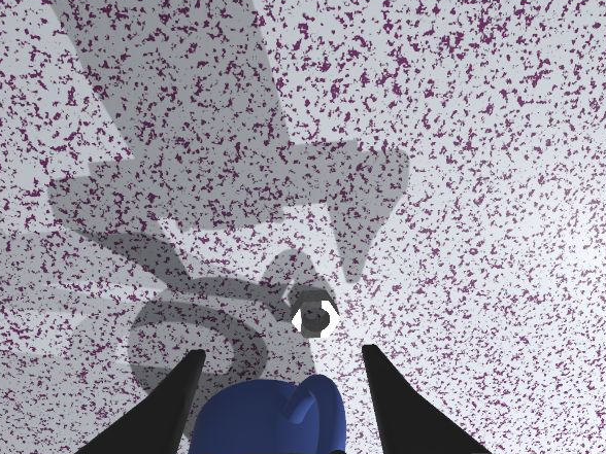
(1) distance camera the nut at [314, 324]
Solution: 18 cm.
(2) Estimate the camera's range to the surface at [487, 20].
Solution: 14 cm.
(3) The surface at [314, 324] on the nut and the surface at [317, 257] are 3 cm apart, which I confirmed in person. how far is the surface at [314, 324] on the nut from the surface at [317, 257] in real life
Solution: 3 cm.
